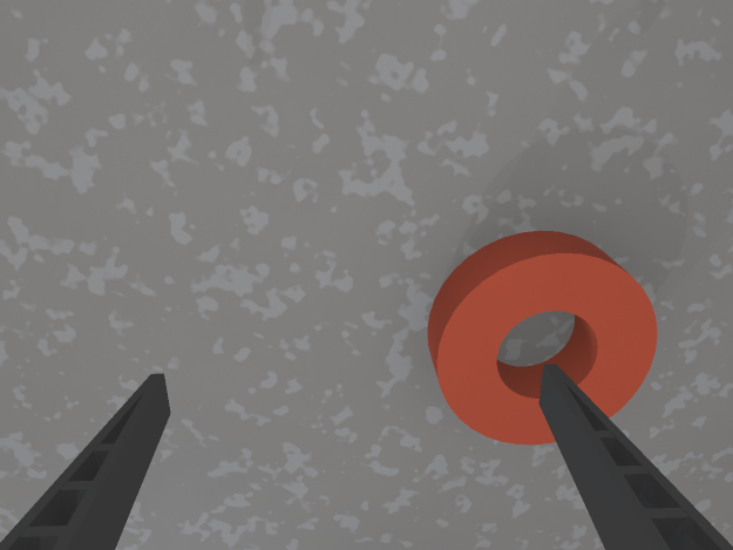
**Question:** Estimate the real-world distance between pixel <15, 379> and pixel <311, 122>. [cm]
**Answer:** About 13.1 cm.

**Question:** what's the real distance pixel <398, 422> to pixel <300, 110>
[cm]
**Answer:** About 11.5 cm.

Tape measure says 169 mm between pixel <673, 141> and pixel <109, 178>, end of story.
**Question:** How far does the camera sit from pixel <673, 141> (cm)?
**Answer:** About 18.4 cm.

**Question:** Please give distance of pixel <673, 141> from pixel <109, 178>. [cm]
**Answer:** 16.9 cm.

